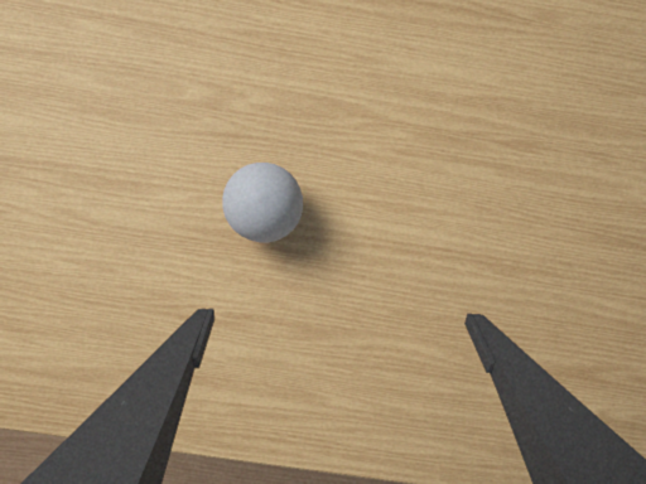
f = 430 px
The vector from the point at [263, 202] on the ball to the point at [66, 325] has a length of 0.193 m.
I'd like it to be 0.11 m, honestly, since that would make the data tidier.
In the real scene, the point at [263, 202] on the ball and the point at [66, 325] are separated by 0.193 m, point to point.
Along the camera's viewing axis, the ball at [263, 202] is 0.288 m out.
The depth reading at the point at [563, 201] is 0.357 m.
